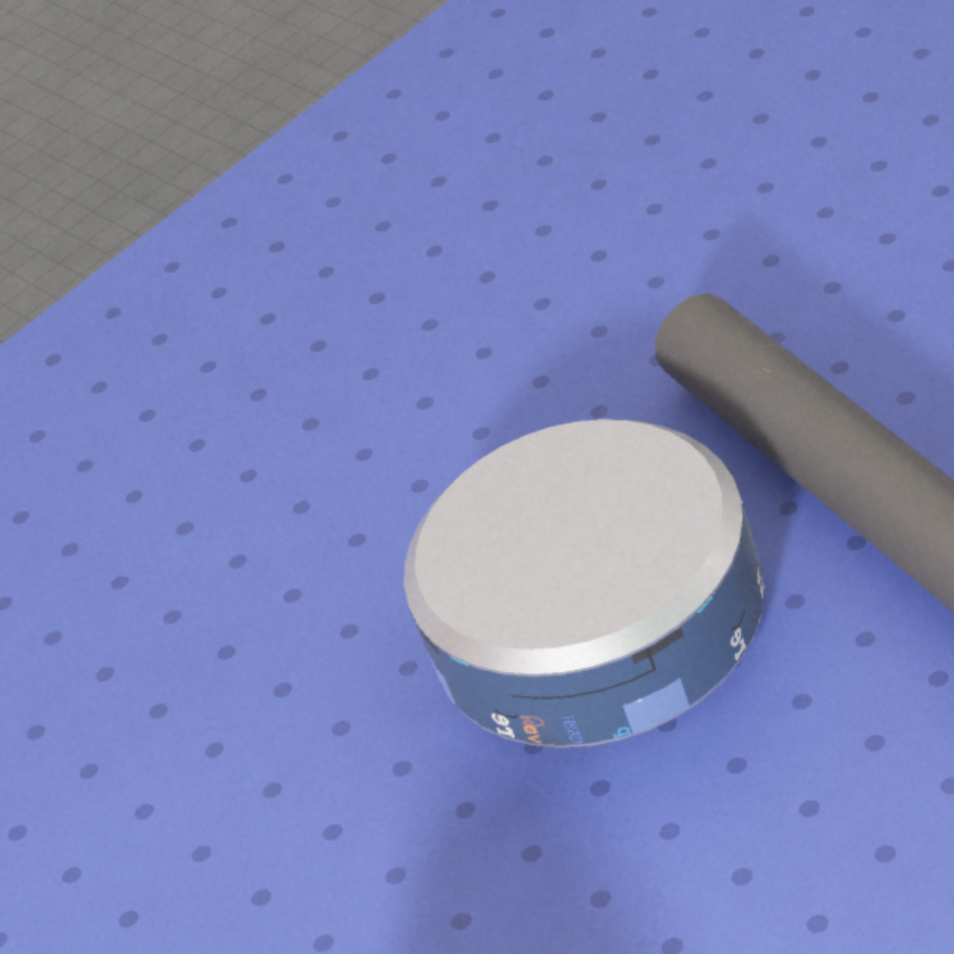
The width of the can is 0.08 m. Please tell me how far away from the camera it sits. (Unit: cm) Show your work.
True size ≈ 8.0 cm, as given
Opposite edges: (422, 637), (749, 528)
Size in the image = sqrt((749 - 422)^2 + (637 - 528)^2) = 345 px
Focal length ≈ 2900 px
Depth = focal length * true size / size in the image = 2900 * 8.0 / 345 = 67.2 cm
